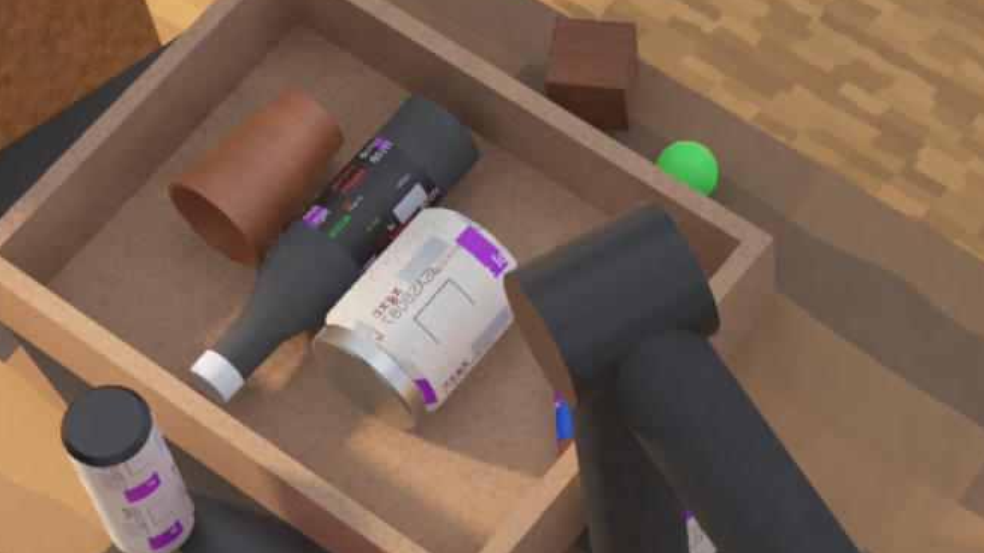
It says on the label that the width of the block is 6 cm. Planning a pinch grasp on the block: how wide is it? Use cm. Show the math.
Real size ≈ 6.0 cm (from the question)
No estimate is needed, so the answer is 6.0 cm.
